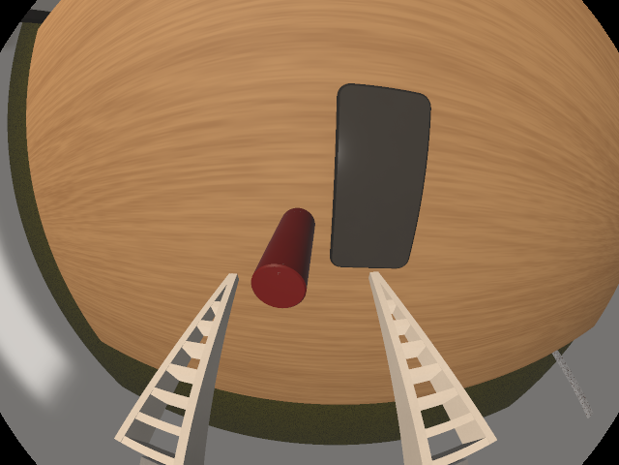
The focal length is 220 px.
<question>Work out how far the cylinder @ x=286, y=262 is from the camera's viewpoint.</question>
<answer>approx. 105 mm</answer>
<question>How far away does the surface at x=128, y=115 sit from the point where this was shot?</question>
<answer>approx. 148 mm</answer>
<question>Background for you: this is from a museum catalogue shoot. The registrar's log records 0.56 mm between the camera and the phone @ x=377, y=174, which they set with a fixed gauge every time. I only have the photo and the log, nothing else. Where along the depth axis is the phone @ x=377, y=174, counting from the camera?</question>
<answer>Roughly 154 mm. The 0.56 mm figure must have the wrong number or unit.</answer>
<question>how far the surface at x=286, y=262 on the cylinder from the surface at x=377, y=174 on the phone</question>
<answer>approx. 96 mm</answer>
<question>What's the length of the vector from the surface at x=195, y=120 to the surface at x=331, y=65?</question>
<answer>approx. 115 mm</answer>
